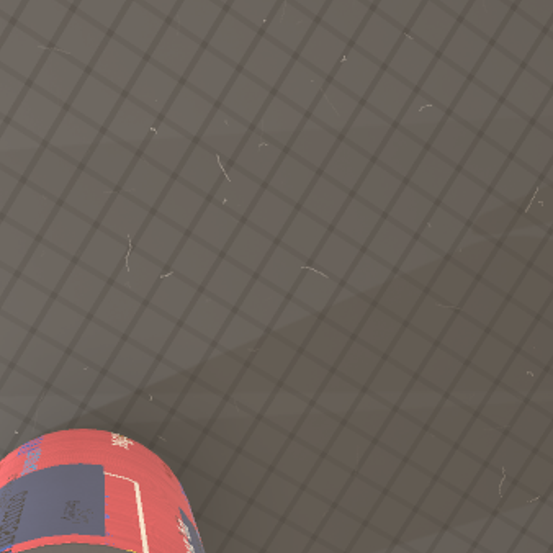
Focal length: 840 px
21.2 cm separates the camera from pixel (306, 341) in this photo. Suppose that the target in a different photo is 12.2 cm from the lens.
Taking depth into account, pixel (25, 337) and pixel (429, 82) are 11.7 cm apart.
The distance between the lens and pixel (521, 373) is 22.4 cm.
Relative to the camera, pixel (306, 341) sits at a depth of 21.2 cm.
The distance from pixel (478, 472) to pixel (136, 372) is 9.4 cm.
